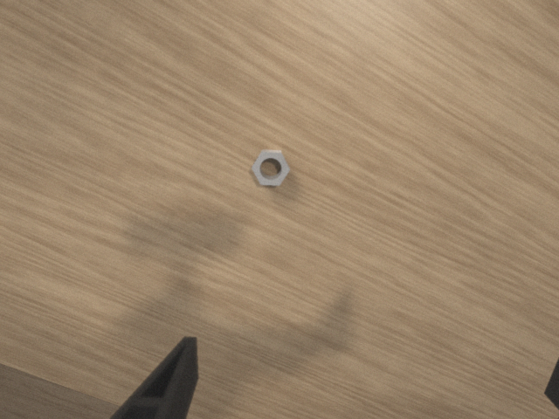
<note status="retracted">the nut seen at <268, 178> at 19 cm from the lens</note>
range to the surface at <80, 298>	21.7 cm
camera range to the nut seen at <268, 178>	18 cm
